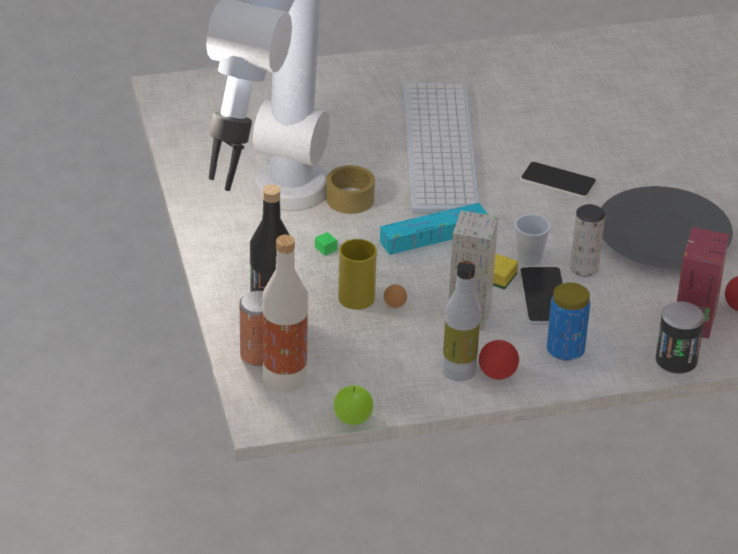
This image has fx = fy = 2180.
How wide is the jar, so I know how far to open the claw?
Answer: 0.07 m
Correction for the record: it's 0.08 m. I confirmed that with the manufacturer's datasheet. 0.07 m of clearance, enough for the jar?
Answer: No
